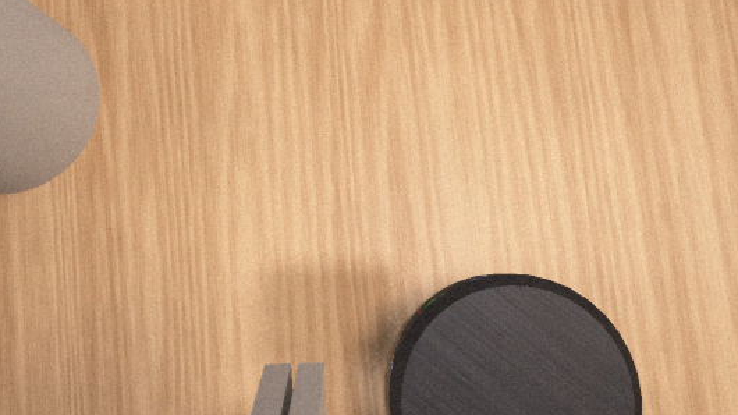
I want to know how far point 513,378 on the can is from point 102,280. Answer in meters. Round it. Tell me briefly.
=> Measured point to point, point 513,378 on the can and point 102,280 are 0.17 m apart.
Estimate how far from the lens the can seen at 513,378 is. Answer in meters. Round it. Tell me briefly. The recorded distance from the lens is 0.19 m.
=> The camera is separated from the can seen at 513,378 by 0.19 m.
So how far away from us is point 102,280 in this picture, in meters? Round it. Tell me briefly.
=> The camera is separated from point 102,280 by 0.24 m.
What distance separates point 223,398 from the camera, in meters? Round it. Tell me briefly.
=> The distance between the lens and point 223,398 is 0.23 m.
